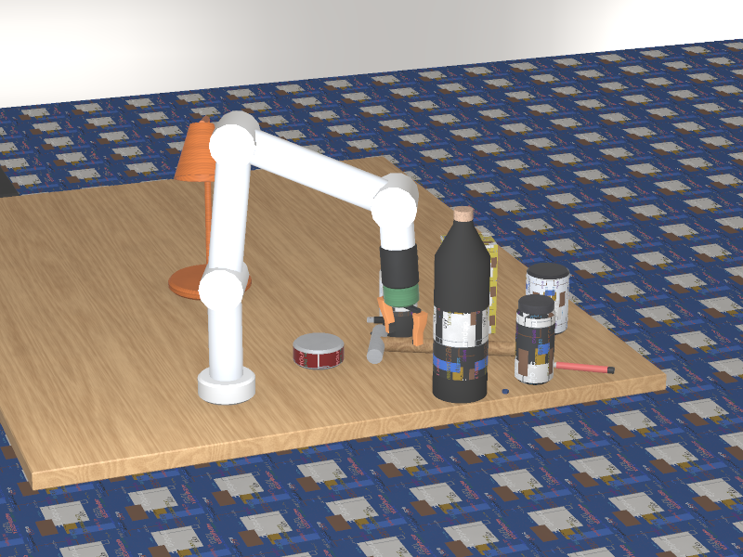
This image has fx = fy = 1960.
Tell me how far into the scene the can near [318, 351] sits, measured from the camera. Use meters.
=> 3.22m
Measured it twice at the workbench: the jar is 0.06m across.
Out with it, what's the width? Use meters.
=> 0.06m
